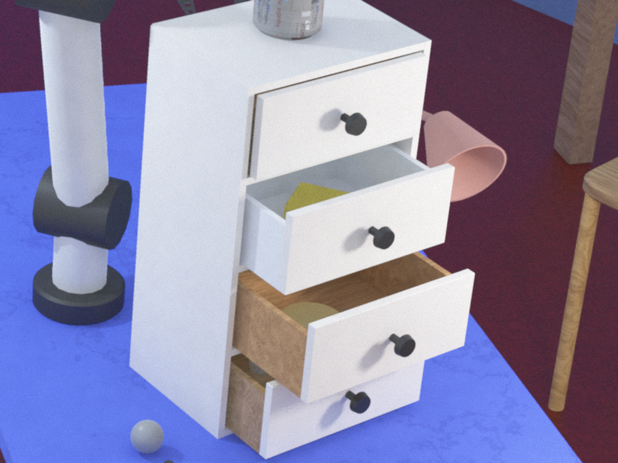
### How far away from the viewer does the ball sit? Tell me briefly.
It's roughly 2.6 m from the lens.

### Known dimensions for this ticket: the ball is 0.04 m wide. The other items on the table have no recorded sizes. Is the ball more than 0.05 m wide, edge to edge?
no

